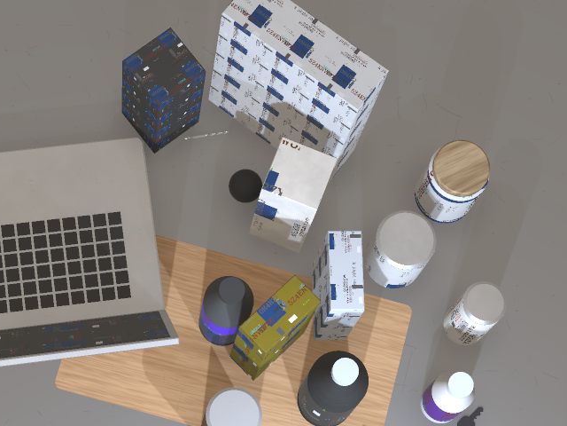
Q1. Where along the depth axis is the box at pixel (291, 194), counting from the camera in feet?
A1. 7 feet

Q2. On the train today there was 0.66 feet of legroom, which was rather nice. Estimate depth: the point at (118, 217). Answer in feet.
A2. 7 feet

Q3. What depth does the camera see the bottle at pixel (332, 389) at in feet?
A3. 7 feet

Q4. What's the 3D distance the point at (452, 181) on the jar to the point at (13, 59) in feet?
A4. 2 feet

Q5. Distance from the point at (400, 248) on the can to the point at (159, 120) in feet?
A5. 1 foot

